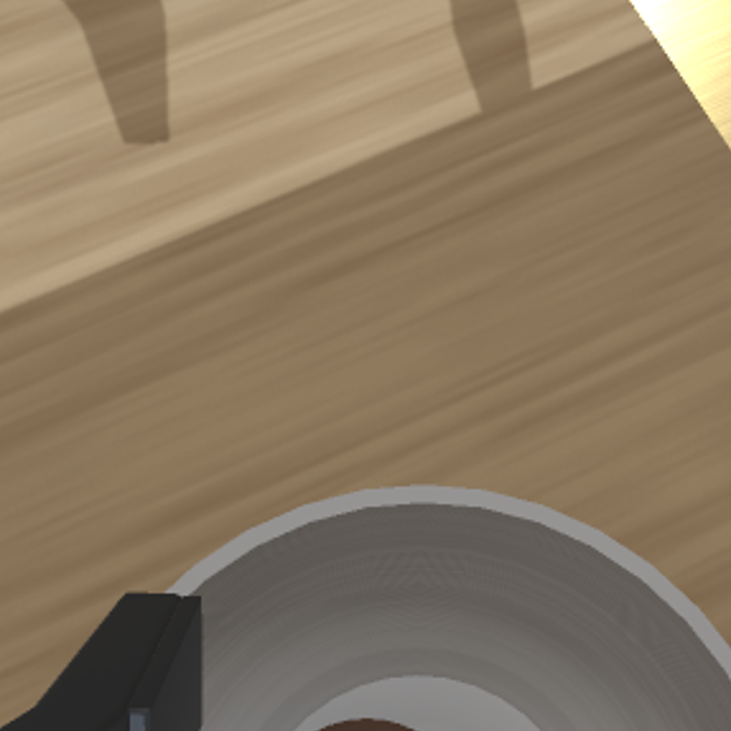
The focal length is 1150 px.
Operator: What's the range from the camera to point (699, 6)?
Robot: 27.3 cm
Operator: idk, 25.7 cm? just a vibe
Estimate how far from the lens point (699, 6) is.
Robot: 27.3 cm
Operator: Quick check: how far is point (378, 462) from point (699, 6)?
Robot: 13.7 cm
